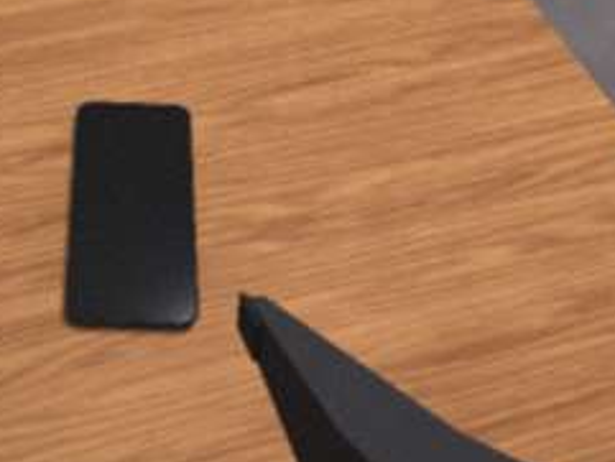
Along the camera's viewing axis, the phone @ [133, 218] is 35cm out.
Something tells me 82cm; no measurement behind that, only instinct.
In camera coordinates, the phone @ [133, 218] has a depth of 35cm.
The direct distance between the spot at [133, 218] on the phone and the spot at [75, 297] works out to 6cm.
